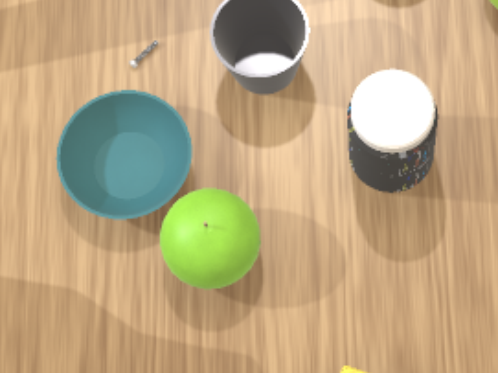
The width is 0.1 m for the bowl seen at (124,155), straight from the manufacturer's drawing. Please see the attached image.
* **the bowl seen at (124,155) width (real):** 0.1 m
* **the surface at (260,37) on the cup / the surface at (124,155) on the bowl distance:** 0.14 m
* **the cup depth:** 1.31 m
